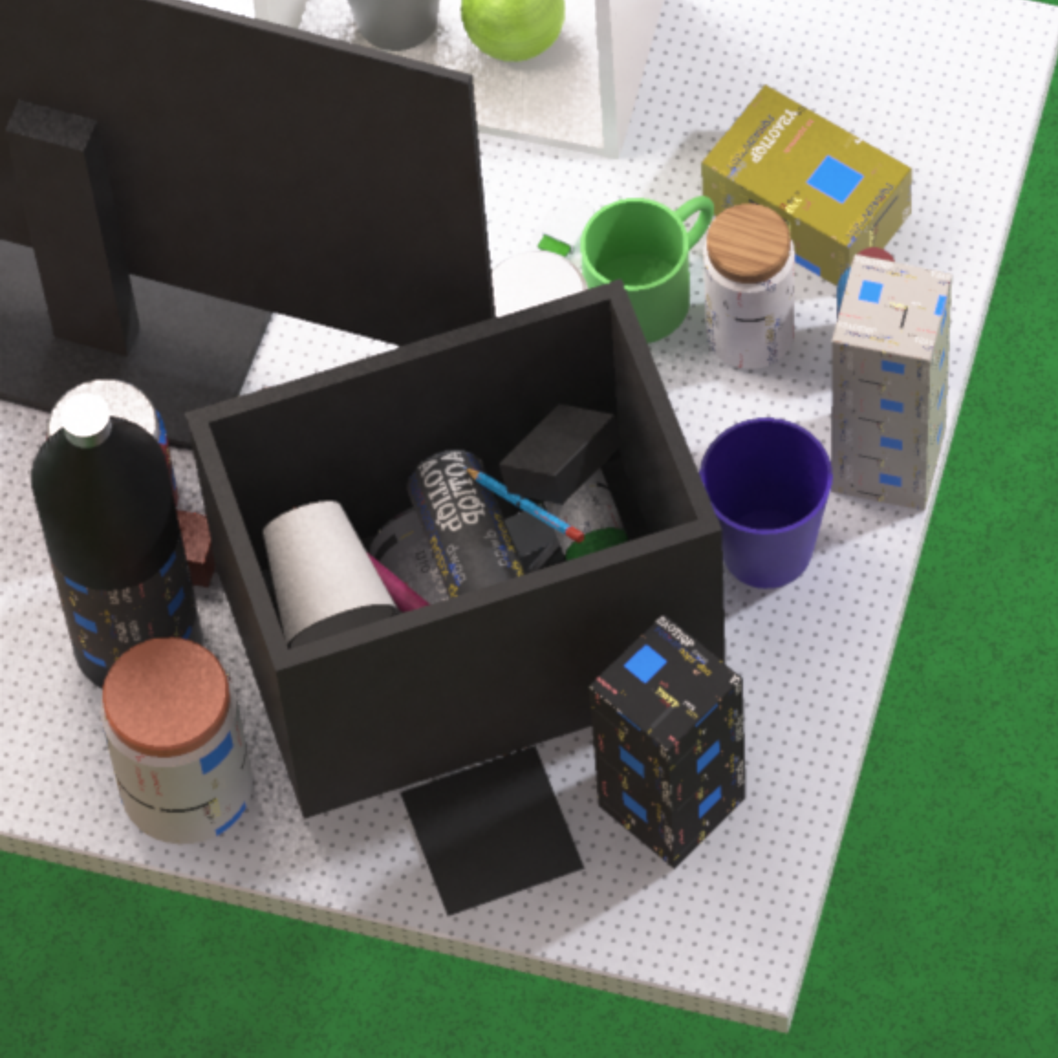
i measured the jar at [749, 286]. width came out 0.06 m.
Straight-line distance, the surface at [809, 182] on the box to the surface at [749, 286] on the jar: 0.13 m.
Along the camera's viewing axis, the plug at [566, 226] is 3.93 m out.
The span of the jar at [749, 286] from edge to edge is 0.06 m.
